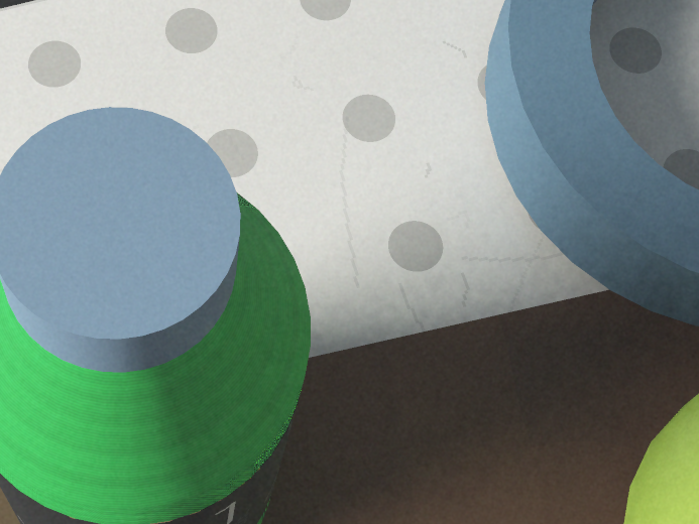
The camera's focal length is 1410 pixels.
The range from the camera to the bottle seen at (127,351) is 16 cm.
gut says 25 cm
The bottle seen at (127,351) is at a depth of 16 cm.
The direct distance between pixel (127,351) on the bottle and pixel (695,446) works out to 12 cm.
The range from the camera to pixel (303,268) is 31 cm.
